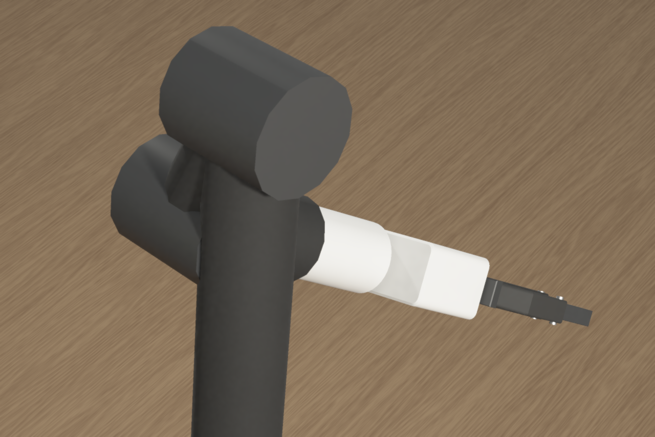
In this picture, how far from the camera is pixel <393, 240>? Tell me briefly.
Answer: Its depth is about 96.7 centimetres.
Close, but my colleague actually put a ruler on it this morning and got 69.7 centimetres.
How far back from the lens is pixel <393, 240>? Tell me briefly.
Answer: The camera is 69.7 centimetres from pixel <393, 240>.
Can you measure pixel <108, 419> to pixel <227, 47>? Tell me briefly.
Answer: It comes to 123.8 centimetres.
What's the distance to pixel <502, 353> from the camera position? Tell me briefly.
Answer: The depth is 181.5 centimetres.
